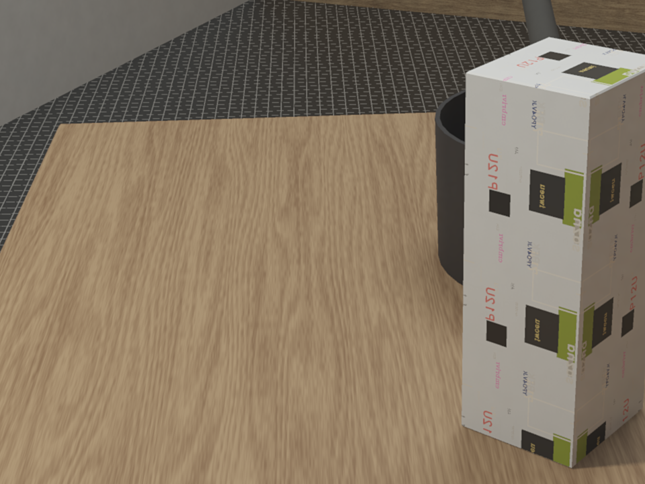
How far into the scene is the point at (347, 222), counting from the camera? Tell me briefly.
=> About 98.4 cm from the camera.
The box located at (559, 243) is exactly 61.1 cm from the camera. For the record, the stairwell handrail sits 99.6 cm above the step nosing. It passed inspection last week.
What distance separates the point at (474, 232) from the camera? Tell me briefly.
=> That's 64 cm.
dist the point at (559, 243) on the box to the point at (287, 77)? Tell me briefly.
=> 326 cm
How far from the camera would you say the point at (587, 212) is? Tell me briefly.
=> 59.9 cm.
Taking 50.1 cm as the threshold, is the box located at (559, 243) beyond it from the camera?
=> Yes.
